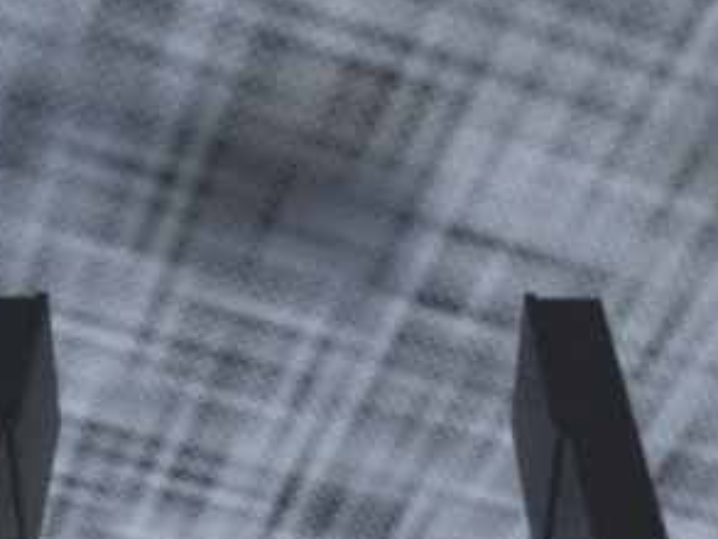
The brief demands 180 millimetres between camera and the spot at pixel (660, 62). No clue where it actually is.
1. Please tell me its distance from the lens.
approximately 142 millimetres
